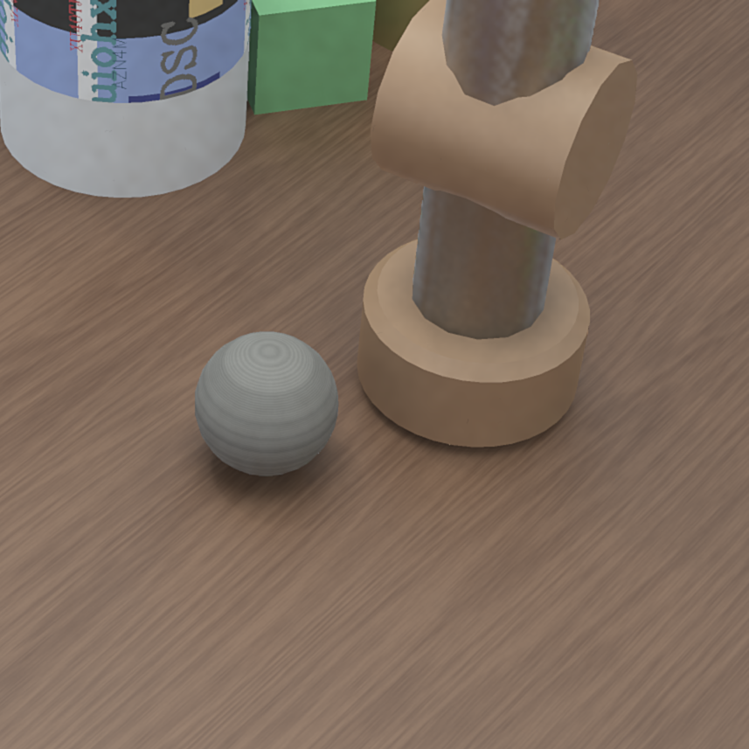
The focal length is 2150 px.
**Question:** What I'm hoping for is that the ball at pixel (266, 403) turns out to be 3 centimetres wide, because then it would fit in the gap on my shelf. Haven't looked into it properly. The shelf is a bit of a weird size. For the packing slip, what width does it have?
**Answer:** About 4.2 centimetres

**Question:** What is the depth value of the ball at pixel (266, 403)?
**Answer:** About 61.8 centimetres

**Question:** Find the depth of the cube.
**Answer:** About 76.6 centimetres

